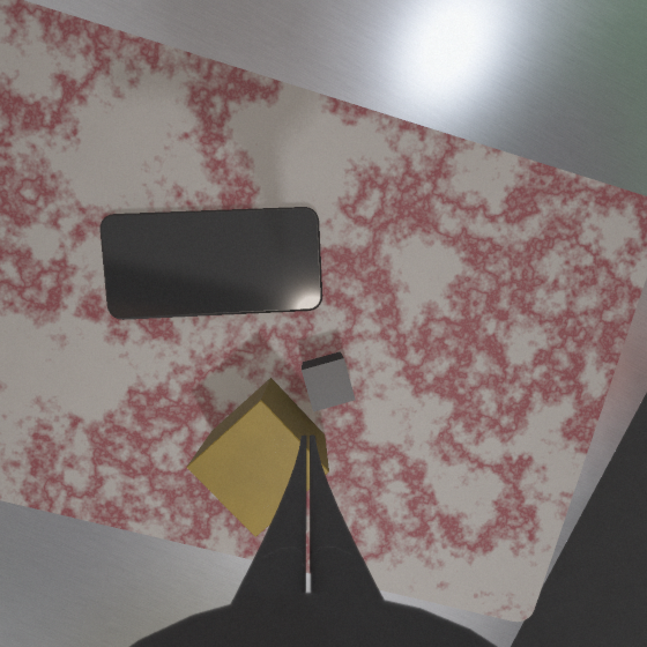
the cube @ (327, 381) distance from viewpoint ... 25.6 centimeters.
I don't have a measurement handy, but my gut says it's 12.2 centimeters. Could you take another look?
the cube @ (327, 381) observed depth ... 25.6 centimeters.
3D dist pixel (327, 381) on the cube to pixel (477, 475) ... 14.9 centimeters.
